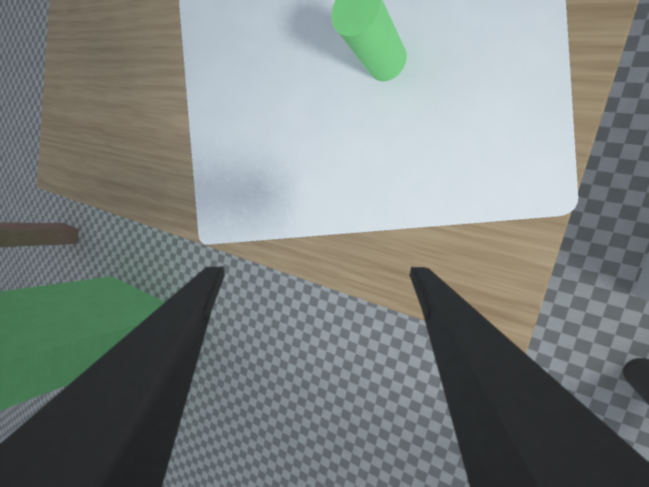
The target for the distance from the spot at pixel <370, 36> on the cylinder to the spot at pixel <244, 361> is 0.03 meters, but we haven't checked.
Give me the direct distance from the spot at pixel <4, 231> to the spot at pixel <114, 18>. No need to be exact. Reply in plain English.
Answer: 1.91 meters
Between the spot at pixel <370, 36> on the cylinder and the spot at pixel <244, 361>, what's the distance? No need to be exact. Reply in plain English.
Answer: About 1.52 meters, straight-line.
